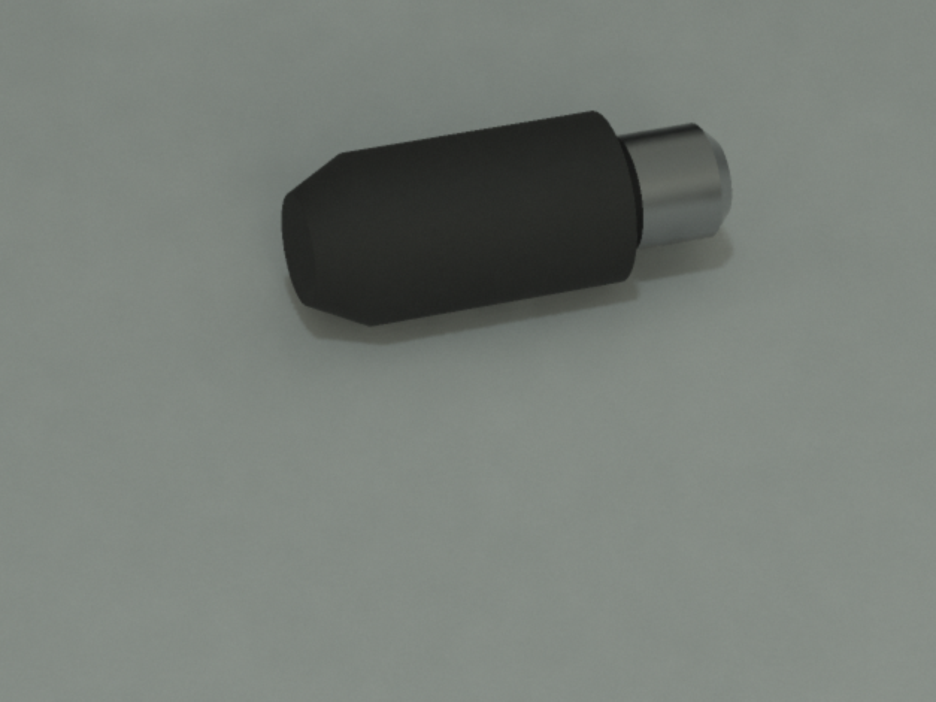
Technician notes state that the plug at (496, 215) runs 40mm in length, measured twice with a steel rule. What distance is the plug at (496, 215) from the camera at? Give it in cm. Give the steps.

Actual span ≈ 4.0 cm (your figure)
Edge pixels: (284, 251), (728, 176)
Apparent span = √((728 - 284)² + (251 - 176)²) = 450 px
Focal length ≈ 4920 px
Depth = focal length × actual span / apparent span = 4920 × 4.0 / 450 = 43.7 cm
